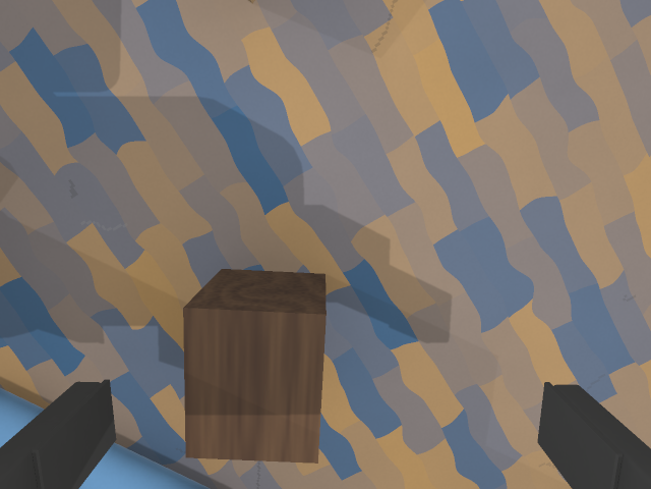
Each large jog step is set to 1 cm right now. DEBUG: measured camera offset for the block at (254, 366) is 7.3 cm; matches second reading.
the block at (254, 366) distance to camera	7.3 cm
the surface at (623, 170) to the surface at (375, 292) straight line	6.3 cm
